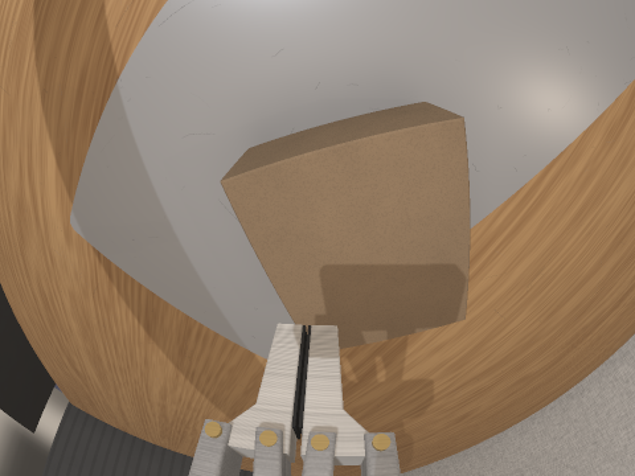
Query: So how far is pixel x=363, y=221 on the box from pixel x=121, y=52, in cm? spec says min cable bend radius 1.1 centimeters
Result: approx 17 centimeters
